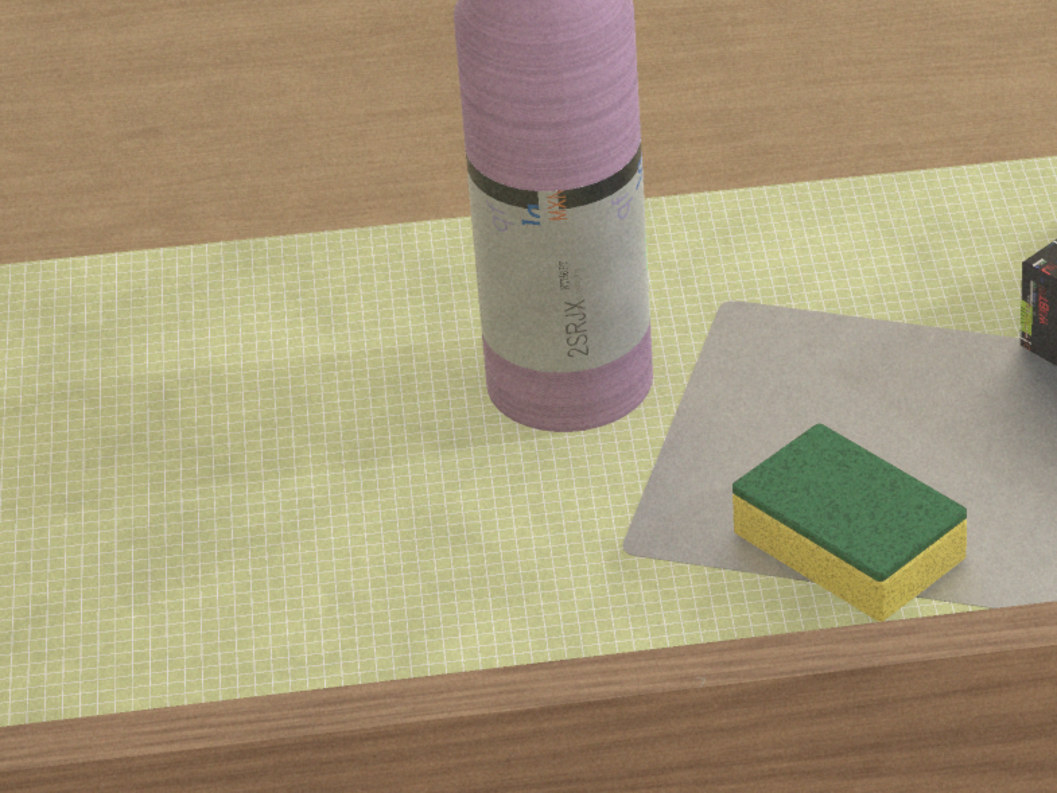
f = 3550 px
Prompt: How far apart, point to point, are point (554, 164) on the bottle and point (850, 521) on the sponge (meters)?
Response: 0.23 meters

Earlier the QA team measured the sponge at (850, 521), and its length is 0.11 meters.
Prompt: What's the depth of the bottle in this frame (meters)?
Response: 1.78 meters

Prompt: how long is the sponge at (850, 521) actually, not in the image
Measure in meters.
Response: 0.11 meters

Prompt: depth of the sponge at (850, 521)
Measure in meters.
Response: 1.78 meters

